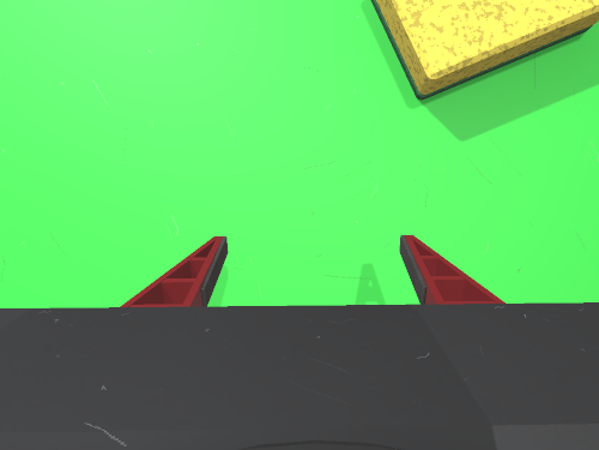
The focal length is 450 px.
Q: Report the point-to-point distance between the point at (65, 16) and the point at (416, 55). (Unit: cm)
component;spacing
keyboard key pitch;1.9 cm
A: 16.7
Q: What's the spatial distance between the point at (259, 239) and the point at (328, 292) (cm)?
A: 3.9
